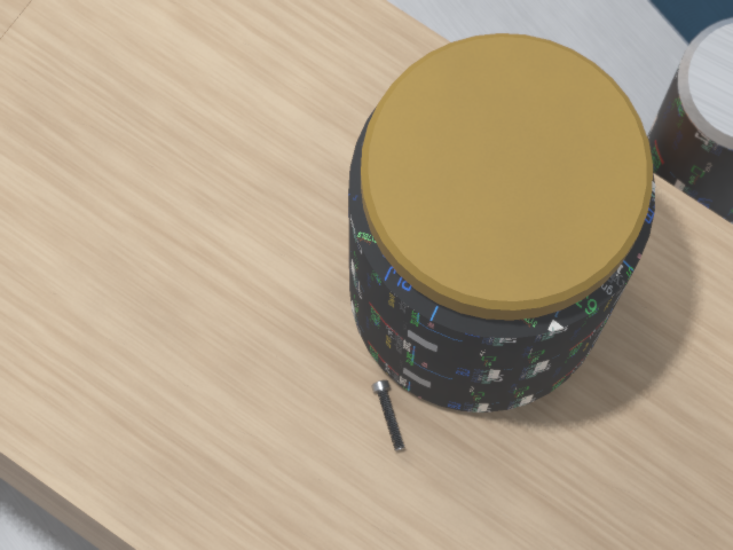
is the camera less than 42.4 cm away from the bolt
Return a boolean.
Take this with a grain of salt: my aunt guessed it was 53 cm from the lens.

False

